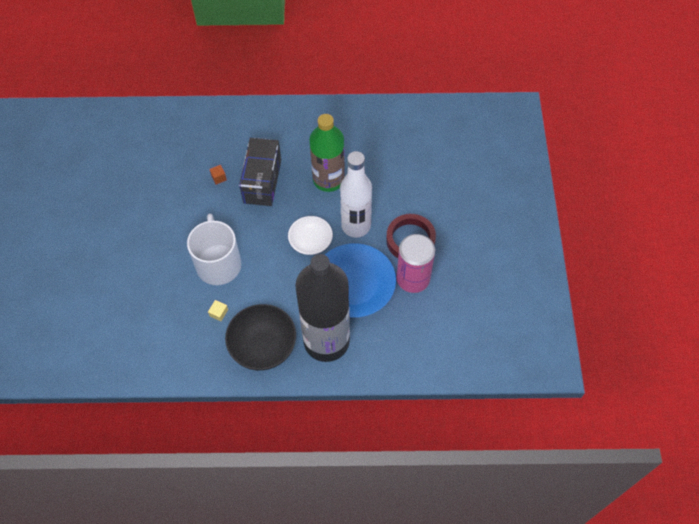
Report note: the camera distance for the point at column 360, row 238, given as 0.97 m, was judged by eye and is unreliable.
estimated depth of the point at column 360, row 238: 1.65 m
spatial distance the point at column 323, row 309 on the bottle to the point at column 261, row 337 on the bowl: 0.27 m
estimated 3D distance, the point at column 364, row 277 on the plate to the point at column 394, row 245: 0.09 m
